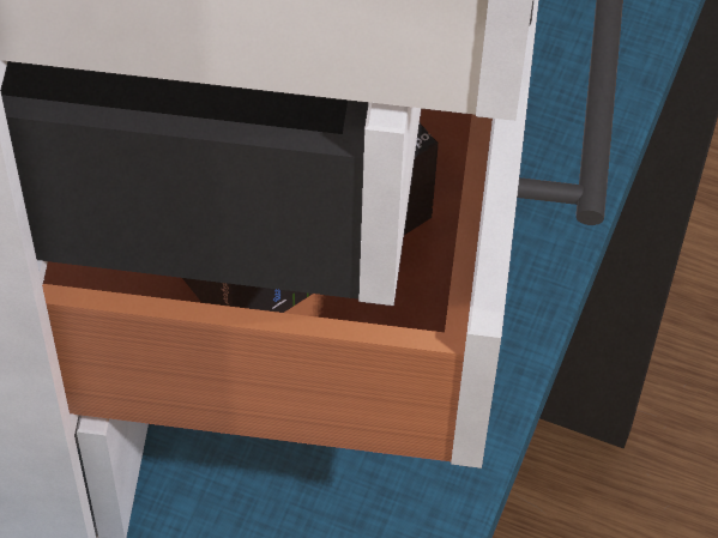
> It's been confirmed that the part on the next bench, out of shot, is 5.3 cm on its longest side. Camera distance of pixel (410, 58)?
Approx. 65.1 cm
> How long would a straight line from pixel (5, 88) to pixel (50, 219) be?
Approx. 8 cm
